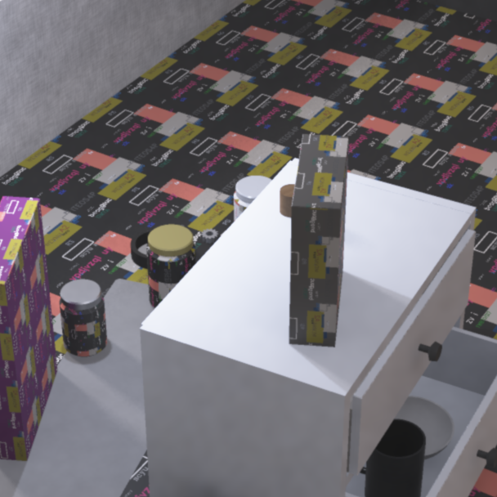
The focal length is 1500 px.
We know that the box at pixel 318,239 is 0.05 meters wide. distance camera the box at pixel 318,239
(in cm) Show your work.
True size ~ 5.0 cm (your figure)
Opposite edges: (291, 239), (343, 241)
Size in pixels = sqrt((343 - 291)**2 + (241 - 239)**2) = 52 px
Distance from the camera = focal length * true size / size in pixels = 1500 * 5.0 / 52 = 144.2 cm
